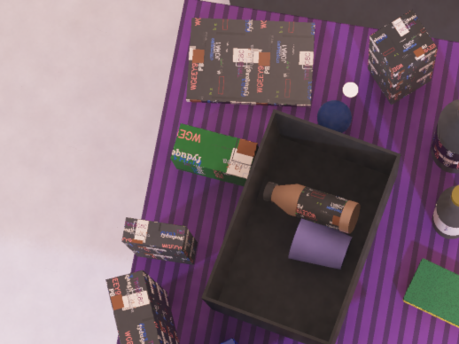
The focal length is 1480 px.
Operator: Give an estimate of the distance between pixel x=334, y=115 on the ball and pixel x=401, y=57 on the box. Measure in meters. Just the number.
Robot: 0.18
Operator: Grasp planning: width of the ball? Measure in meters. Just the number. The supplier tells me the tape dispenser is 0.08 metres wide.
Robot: 0.05
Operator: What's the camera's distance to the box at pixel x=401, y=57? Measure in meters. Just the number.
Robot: 2.17
